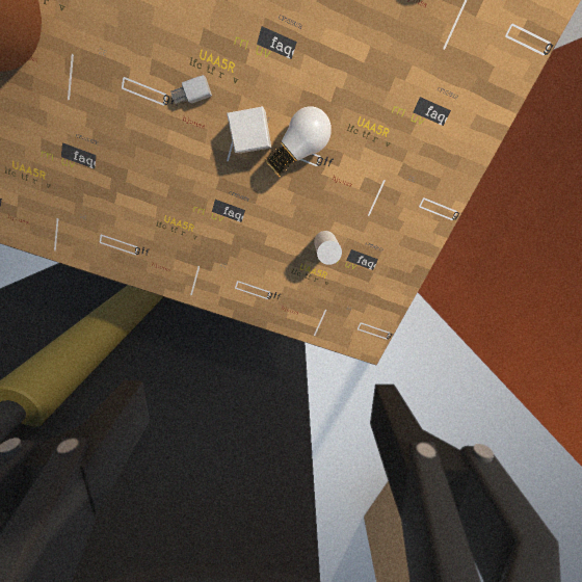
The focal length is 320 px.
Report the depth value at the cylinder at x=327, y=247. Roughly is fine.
14 inches

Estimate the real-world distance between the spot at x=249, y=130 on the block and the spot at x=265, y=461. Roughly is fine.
21 inches

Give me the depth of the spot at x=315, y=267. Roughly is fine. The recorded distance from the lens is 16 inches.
16 inches

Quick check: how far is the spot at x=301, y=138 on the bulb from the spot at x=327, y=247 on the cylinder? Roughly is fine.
4 inches

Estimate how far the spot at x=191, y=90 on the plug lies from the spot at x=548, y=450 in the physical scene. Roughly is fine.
71 inches

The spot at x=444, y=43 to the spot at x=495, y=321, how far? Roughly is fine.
21 inches

